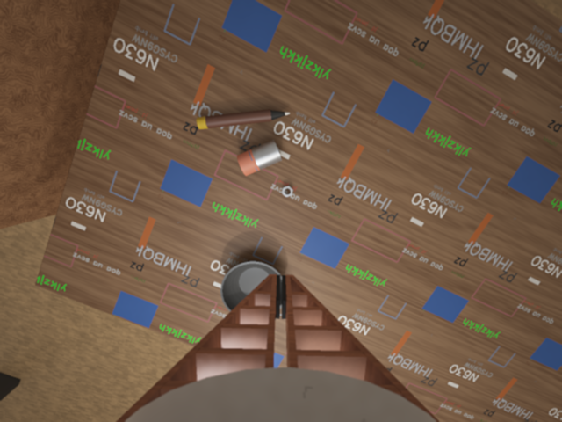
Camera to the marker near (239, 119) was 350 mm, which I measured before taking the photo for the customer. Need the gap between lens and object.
350 mm

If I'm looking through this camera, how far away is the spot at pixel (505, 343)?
463 mm

